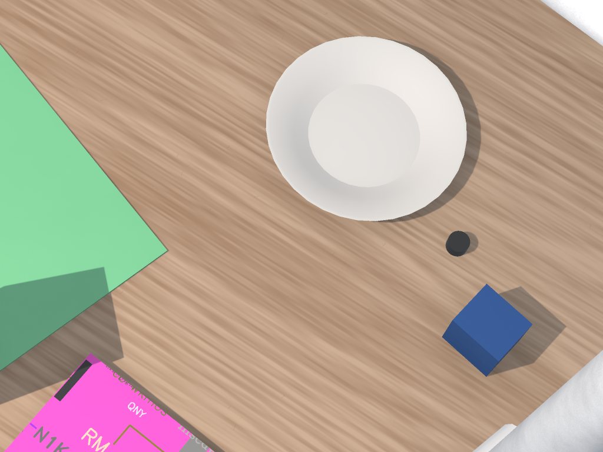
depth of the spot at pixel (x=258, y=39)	128.1 cm.
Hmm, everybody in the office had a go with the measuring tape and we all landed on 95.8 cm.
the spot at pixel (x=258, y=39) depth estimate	95.8 cm.
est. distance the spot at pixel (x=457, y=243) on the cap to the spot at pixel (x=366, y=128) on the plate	9.7 cm.
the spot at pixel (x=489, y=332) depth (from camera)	86.2 cm.
